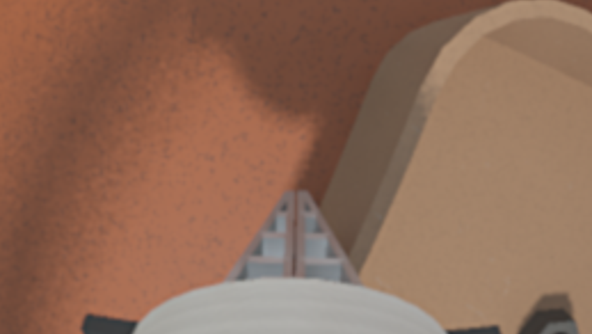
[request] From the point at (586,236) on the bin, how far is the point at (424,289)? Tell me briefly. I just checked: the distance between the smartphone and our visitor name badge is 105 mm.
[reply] Around 99 mm.
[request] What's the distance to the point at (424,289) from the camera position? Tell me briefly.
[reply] It's roughly 247 mm from the lens.
